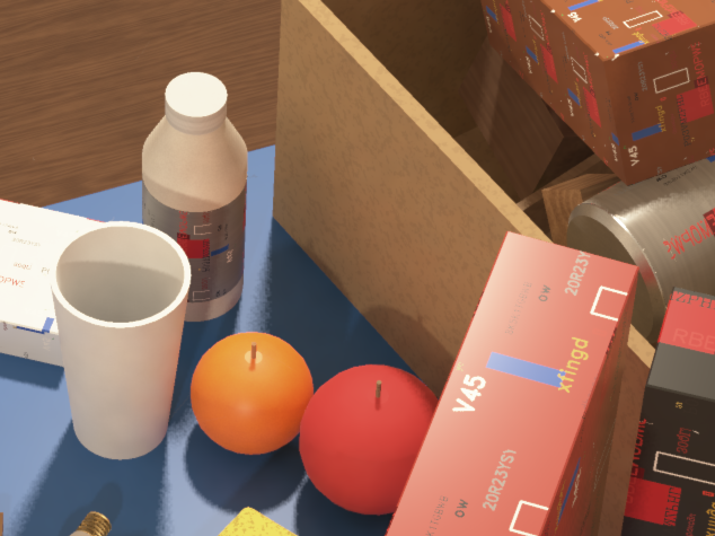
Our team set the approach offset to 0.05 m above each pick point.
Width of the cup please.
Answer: In reality, the cup is 0.06 m wide.
